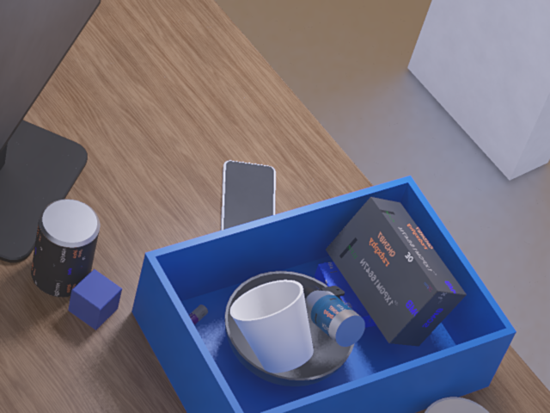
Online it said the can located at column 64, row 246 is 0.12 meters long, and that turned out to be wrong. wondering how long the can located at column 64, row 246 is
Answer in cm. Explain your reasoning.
Distance from the camera ≈ 225.5 cm
Edge pixels: (54, 296), (74, 199)
Apparent size = sqrt((74 - 54)^2 + (296 - 199)^2) = 99 px
Focal length ≈ 1840 px
True size = distance from the camera * apparent size / focal length = 225.5 * 99 / 1840 = 12.1 cm
